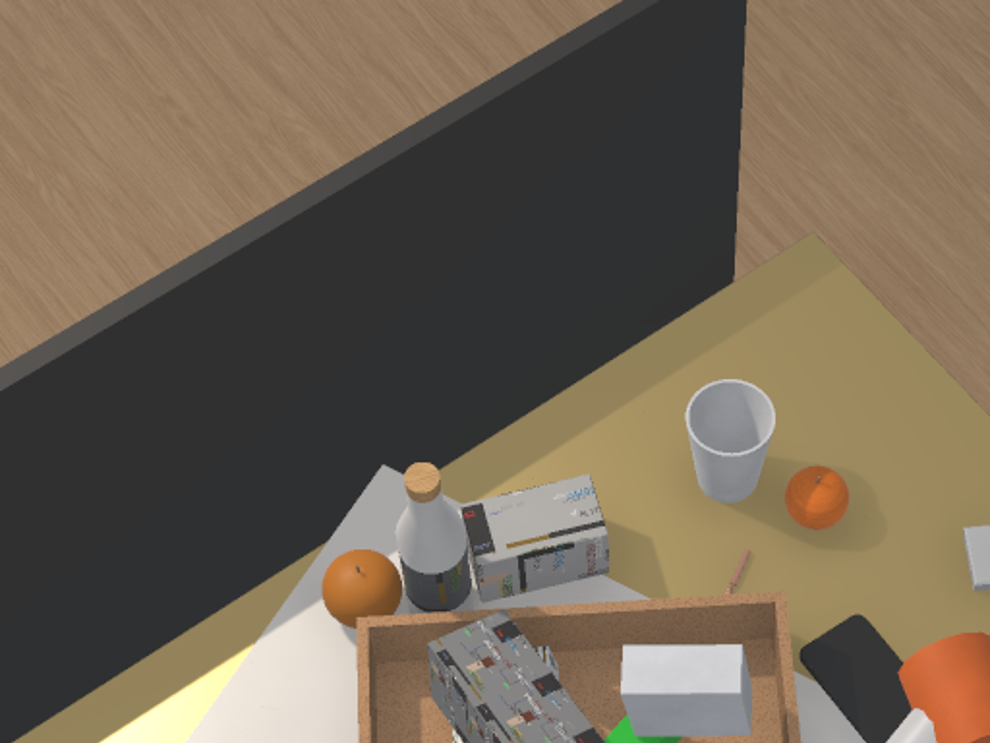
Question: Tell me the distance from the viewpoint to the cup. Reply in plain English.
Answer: Close to 2.5 m.

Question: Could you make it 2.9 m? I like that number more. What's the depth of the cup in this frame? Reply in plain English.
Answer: 2.5 m from the camera.

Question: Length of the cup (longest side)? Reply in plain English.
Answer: I make the cup about 0.1 m.

